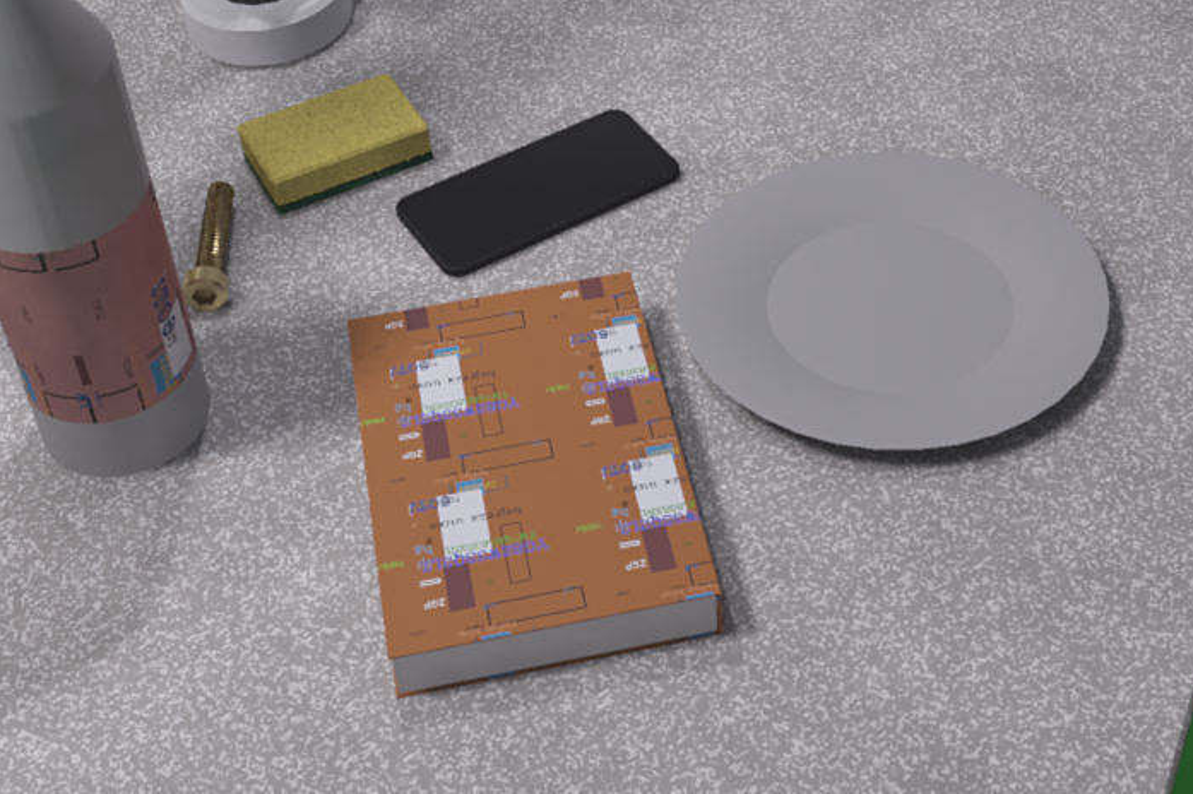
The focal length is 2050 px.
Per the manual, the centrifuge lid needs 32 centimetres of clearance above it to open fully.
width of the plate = 23 centimetres.
